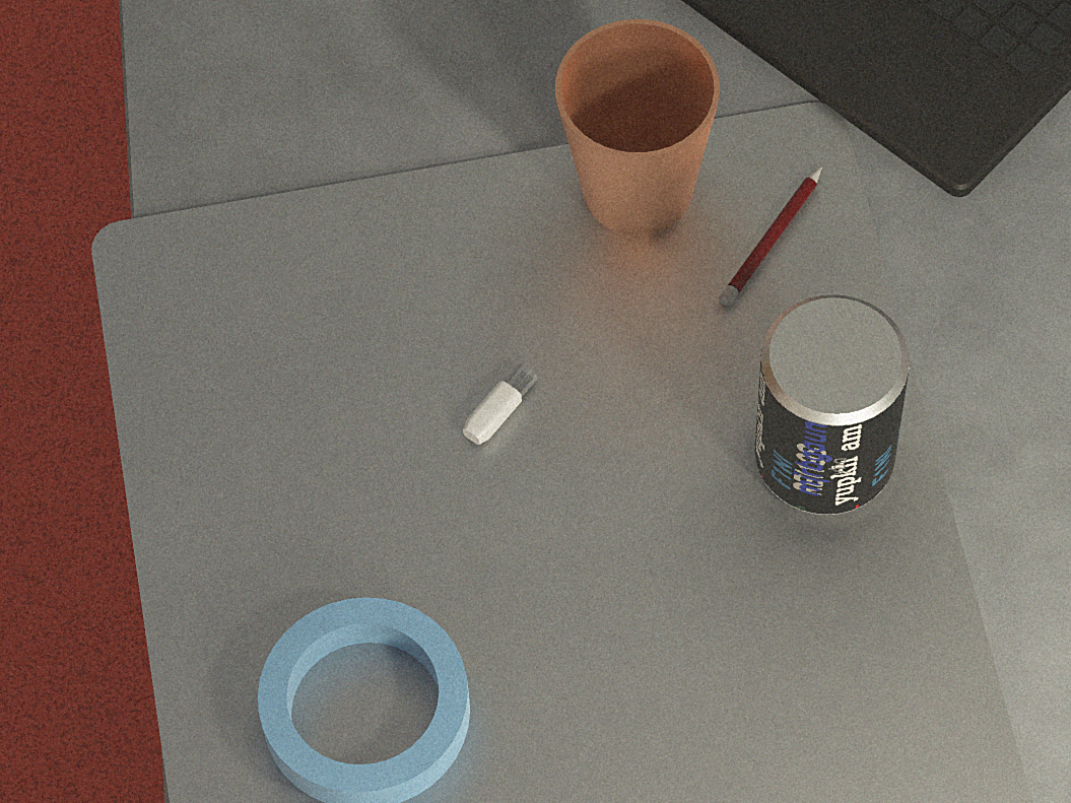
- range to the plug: 1.72 m.
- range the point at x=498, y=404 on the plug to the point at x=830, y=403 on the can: 0.2 m.
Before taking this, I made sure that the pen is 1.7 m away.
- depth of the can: 1.54 m.
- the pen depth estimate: 1.7 m.
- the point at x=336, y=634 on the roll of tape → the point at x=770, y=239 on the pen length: 0.31 m.
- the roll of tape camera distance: 1.58 m.
